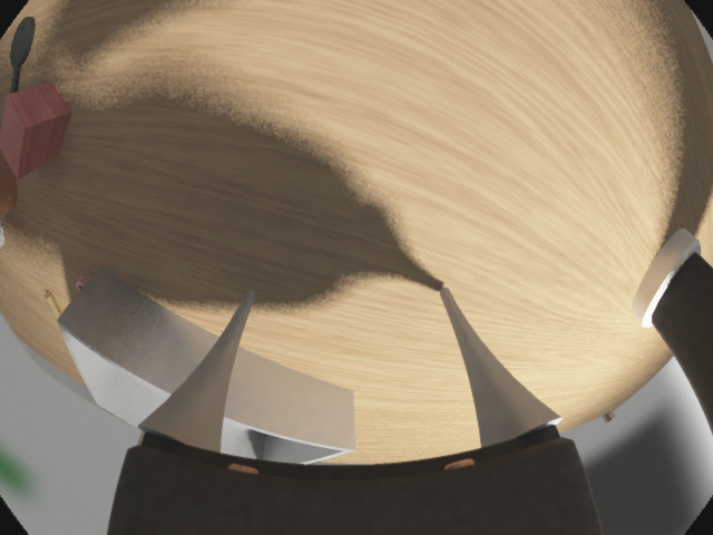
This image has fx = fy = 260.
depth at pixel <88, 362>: 89 mm
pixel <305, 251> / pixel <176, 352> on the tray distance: 77 mm
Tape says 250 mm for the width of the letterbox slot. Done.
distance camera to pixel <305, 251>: 89 mm
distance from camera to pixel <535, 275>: 101 mm
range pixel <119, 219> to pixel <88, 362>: 97 mm
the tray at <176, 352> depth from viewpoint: 94 mm
